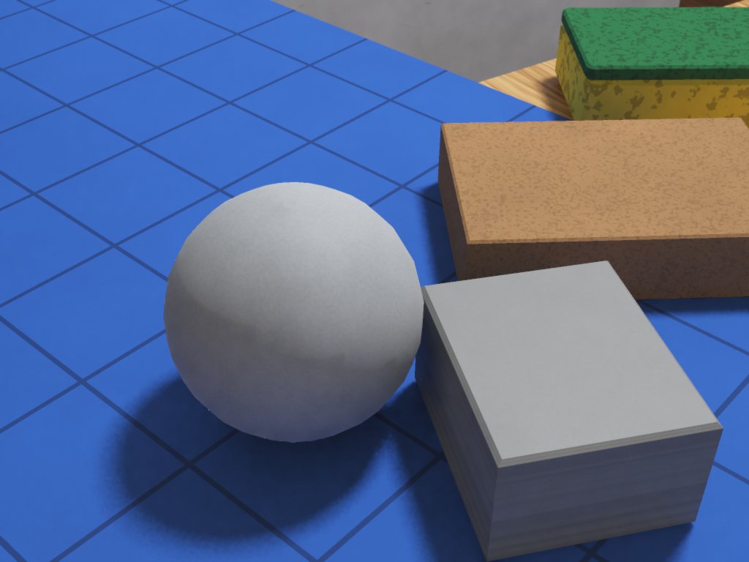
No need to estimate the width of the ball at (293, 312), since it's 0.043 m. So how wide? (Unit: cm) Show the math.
Real span ~ 4.3 cm (your figure)
So the width is 4.3 cm.
